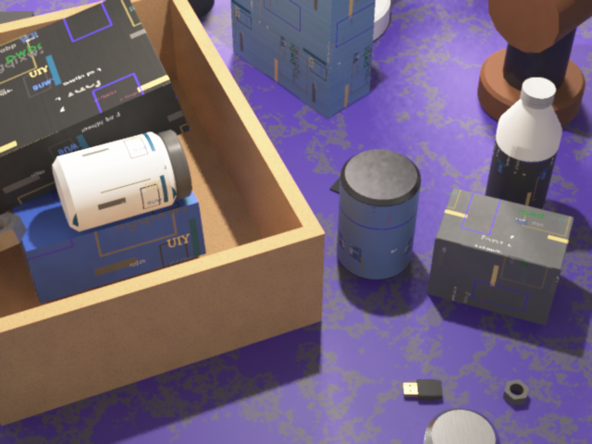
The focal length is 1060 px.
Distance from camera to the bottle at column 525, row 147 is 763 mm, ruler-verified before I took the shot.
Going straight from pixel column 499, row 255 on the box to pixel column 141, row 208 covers 247 mm.
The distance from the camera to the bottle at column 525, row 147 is 763 mm.
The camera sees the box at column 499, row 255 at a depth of 727 mm.
